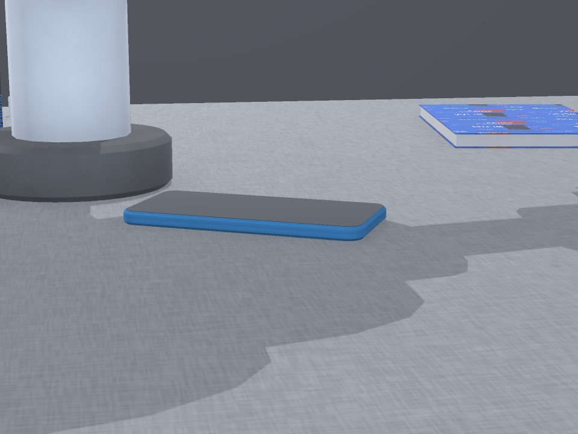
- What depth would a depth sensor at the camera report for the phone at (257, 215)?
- approximately 620 mm
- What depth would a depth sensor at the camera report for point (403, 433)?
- approximately 343 mm
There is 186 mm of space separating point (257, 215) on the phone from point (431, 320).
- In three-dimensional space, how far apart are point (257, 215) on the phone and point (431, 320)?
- 186 mm
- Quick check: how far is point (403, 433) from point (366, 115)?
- approximately 821 mm
